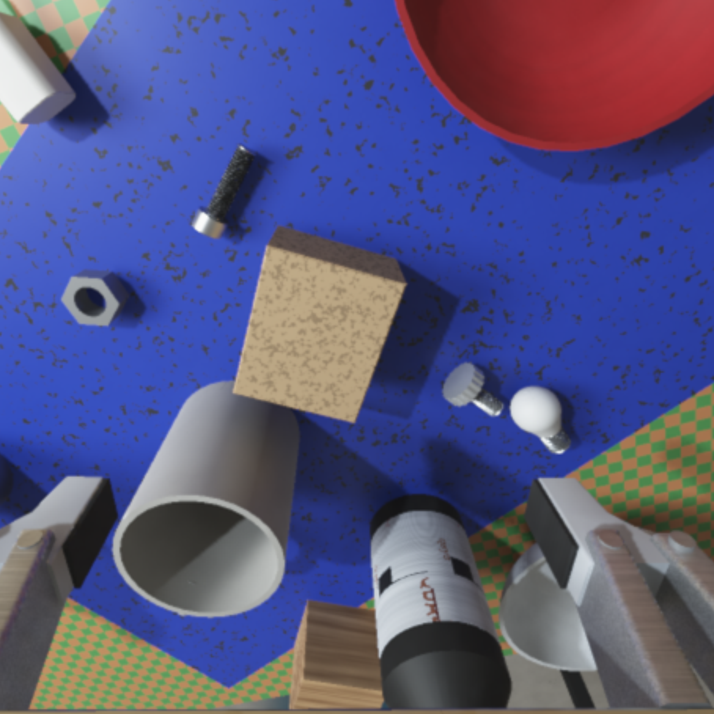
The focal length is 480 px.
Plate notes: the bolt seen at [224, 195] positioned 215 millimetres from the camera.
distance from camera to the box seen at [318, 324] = 213 millimetres
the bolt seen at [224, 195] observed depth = 215 millimetres
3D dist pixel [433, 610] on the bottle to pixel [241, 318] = 179 millimetres
